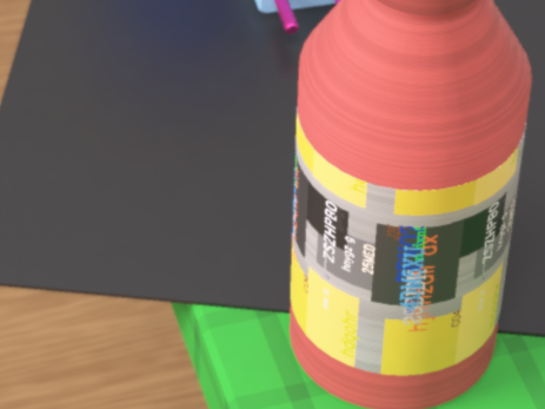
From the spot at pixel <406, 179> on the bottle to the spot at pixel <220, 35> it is 183mm.
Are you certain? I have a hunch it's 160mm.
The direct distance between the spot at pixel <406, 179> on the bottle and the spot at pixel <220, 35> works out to 183mm.
